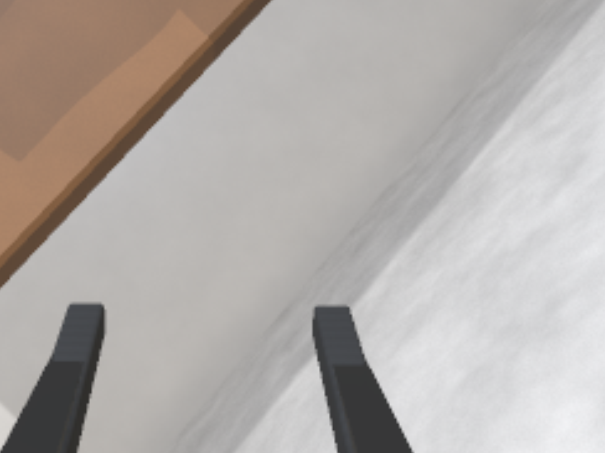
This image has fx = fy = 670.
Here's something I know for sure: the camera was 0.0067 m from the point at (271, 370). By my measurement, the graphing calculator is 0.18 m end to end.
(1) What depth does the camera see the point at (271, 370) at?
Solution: About 0.654 m, going by the photo. Is 0.0067 m a typo?
